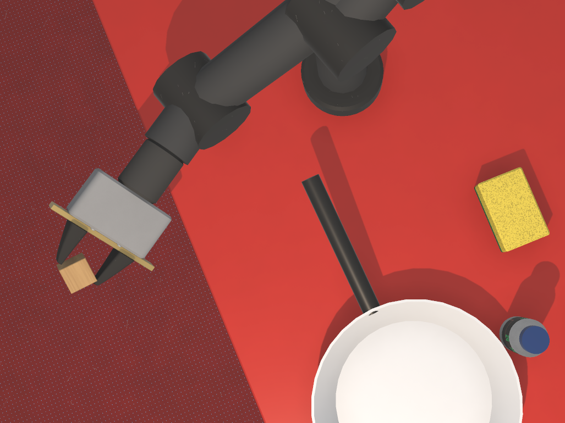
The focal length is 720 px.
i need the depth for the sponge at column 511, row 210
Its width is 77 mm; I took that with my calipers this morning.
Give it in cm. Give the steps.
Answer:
Actual span = 7.7 cm (given)
Edges: (487, 220), (535, 200)
Span in the image = √((535 - 487)² + (220 - 200)²) = 52 px
Distance = focal length × actual span / span in the image = 720 × 7.7 / 52 = 106.6 cm
